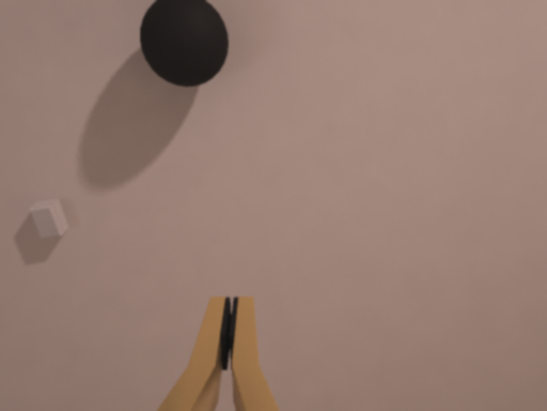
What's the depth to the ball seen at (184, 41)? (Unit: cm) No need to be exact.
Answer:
28 cm
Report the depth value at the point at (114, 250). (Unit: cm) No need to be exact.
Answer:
41 cm
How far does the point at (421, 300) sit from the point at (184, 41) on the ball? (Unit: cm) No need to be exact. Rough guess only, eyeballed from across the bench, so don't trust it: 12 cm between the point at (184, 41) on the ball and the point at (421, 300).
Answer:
38 cm
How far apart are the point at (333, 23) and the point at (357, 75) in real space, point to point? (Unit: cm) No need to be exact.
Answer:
5 cm
